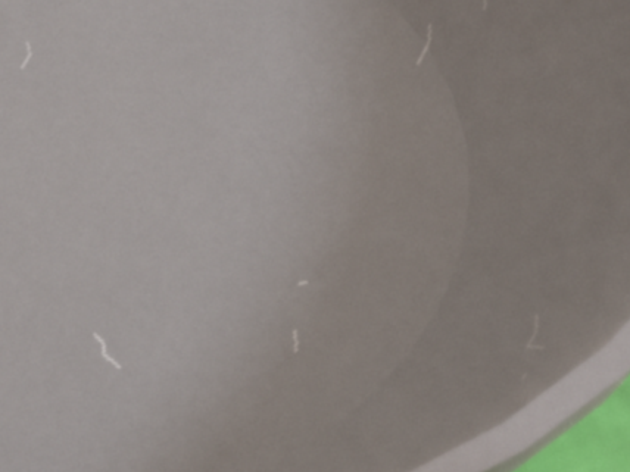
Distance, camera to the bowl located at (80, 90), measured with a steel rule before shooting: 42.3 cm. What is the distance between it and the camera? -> 42.3 cm
